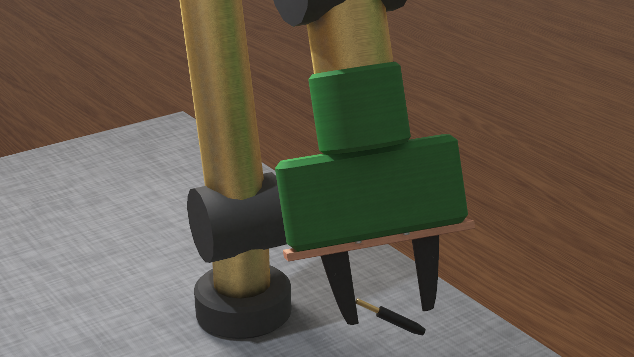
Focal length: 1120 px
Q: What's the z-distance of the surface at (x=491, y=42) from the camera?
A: 392.4 centimeters.
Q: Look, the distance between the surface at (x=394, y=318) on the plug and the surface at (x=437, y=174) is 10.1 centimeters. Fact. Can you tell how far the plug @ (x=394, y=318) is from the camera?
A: 75.2 centimeters.
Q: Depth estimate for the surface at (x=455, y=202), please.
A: That's 74.4 centimeters.
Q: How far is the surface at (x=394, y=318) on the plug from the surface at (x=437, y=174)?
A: 10.1 centimeters
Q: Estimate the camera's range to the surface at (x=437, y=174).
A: That's 74.1 centimeters.
